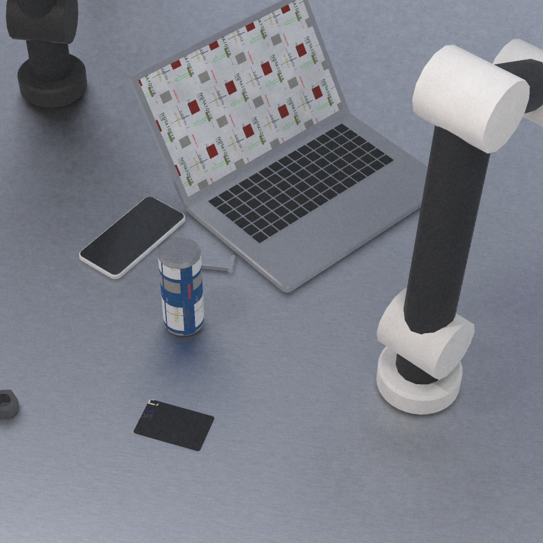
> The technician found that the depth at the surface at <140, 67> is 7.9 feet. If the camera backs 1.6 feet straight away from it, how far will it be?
9.5 feet
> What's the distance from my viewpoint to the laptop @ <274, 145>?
about 7.2 feet
